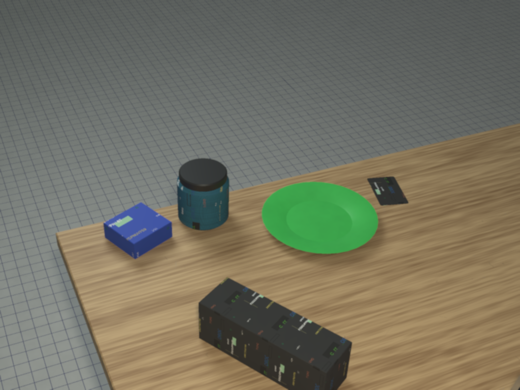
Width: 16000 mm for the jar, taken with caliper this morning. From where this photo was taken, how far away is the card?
Around 1385 mm.
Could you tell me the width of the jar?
16000 mm can't be right. It looks like about 85 mm.
